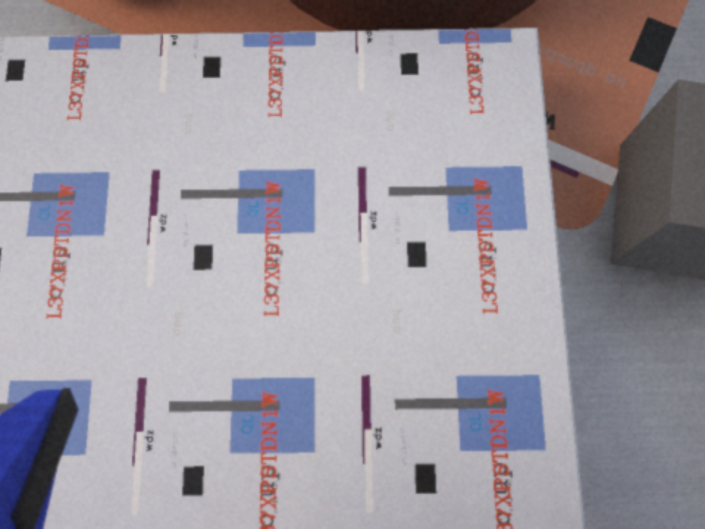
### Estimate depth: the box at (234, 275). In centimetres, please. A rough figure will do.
It's about 16 centimetres away.

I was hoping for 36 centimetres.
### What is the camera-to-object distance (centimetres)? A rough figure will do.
Roughly 16 centimetres.

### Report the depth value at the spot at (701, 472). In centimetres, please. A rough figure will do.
Roughly 18 centimetres from the viewpoint.

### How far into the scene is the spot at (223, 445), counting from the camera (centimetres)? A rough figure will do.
Approximately 15 centimetres.

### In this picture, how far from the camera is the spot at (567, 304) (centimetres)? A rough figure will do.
It's roughly 19 centimetres from the lens.

